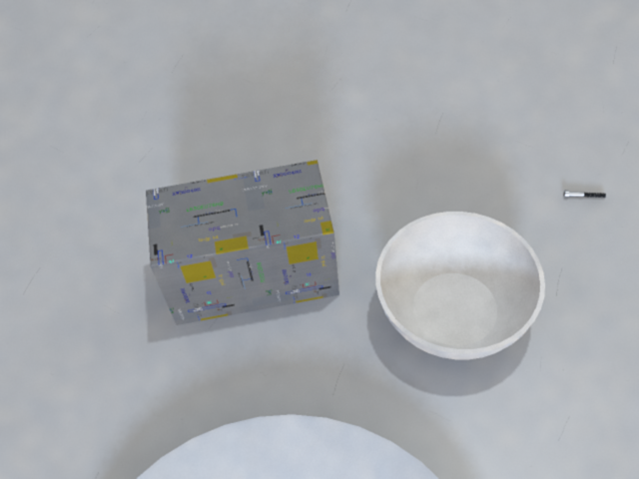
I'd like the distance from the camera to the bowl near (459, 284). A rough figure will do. 57 centimetres
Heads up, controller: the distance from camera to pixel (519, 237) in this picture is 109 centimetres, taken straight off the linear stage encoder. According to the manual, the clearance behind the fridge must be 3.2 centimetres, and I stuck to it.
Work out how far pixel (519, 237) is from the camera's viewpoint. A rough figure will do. 109 centimetres
